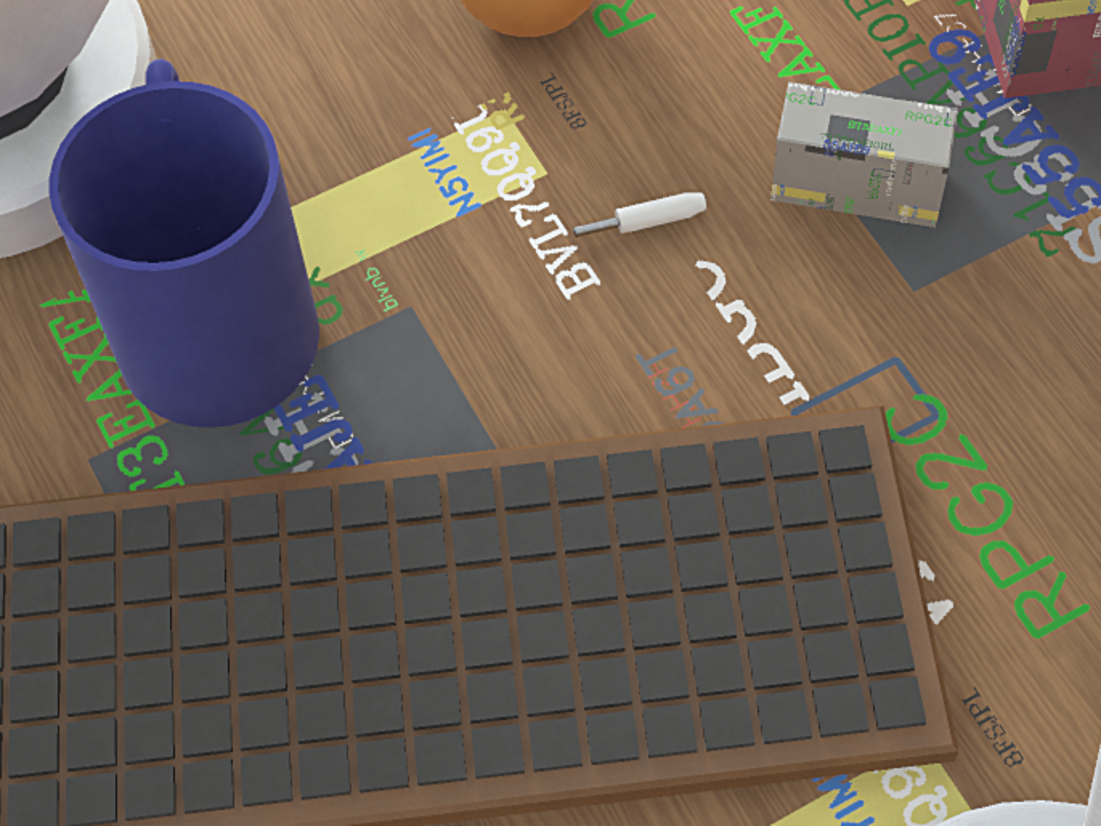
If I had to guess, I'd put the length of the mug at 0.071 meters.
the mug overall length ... 0.129 meters
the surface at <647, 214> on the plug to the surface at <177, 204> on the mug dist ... 0.177 meters
